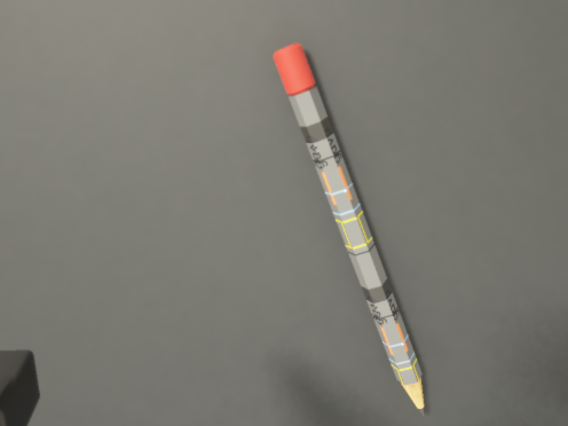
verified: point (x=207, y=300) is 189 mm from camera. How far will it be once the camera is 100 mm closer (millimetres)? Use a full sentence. It works out to 89 mm.
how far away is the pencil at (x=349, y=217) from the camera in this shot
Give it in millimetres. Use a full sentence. The z-distance from the camera to the pencil at (x=349, y=217) is 165 mm.
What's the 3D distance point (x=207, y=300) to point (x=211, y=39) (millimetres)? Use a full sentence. As the crow flies, point (x=207, y=300) to point (x=211, y=39) is 91 mm.
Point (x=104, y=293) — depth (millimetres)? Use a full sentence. The distance between the lens and point (x=104, y=293) is 191 mm.
